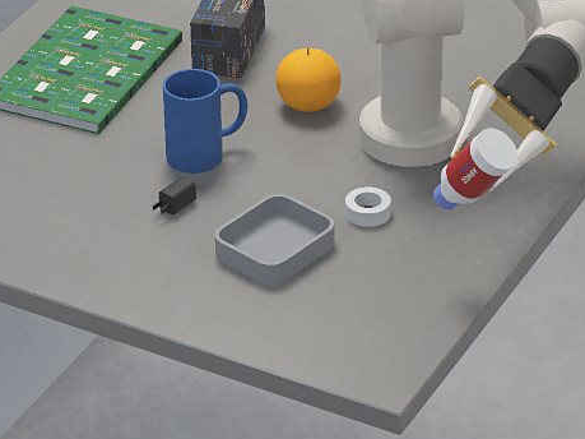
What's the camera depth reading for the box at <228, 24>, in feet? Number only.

11.3

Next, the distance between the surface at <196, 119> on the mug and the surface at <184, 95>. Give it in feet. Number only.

0.2

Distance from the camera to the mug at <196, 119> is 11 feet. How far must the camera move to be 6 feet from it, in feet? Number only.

5

